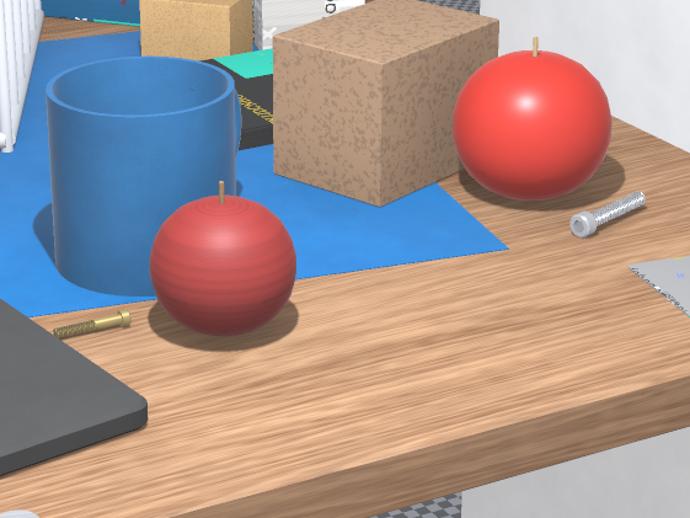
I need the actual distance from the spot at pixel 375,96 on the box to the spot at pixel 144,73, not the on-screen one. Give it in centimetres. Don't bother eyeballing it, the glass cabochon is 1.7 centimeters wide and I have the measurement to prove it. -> 12.3 centimeters
